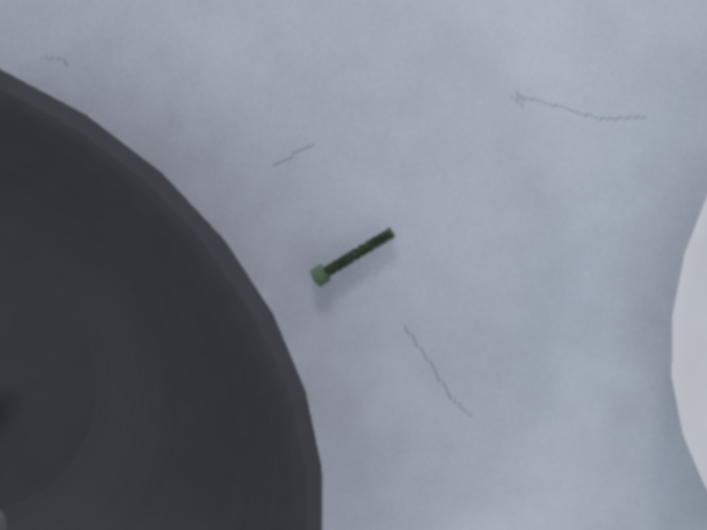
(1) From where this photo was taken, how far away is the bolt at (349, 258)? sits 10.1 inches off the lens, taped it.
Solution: 10.1 inches.
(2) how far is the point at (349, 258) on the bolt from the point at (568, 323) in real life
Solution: 2.2 inches.
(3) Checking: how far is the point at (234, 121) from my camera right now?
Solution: 9.8 inches.
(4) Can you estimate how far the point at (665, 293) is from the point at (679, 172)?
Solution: 1.1 inches.
